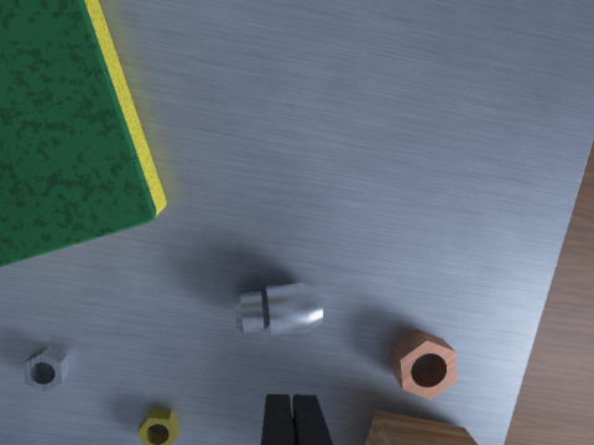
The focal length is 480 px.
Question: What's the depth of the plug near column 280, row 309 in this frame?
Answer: Roughly 20 cm.

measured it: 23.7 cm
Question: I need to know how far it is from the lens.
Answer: 23.7 cm.

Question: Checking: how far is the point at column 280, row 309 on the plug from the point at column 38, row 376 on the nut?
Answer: Roughly 13.5 cm.

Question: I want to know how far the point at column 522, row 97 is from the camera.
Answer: Roughly 25.8 cm.

